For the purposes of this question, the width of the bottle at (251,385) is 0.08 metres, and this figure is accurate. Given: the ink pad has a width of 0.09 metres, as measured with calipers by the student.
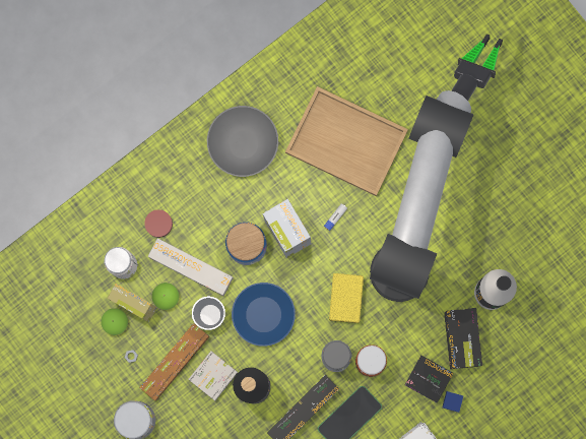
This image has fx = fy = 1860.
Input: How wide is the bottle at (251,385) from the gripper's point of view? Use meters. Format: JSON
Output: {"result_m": 0.08}
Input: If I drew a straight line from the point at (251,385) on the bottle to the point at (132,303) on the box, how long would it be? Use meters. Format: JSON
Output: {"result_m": 0.34}
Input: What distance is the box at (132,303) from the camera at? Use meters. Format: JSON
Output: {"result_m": 3.9}
